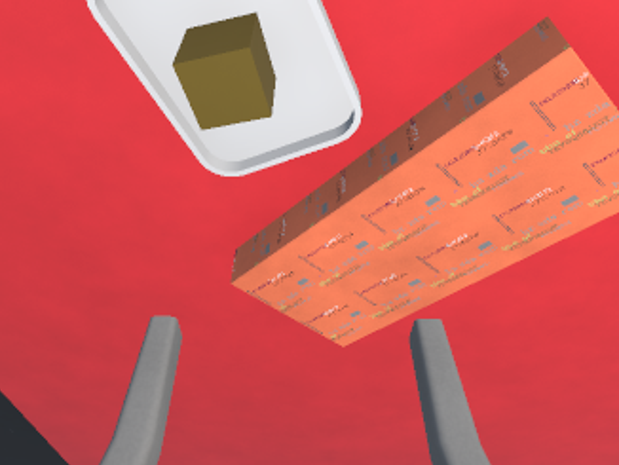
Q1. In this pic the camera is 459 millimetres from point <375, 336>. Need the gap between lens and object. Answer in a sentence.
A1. Along the camera's viewing axis, point <375, 336> is 459 millimetres out.

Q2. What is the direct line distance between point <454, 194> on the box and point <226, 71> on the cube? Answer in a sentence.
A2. In the real scene, point <454, 194> on the box and point <226, 71> on the cube are separated by 144 millimetres, point to point.

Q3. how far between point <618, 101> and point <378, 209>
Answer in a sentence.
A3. The distance from point <618, 101> to point <378, 209> is 141 millimetres.

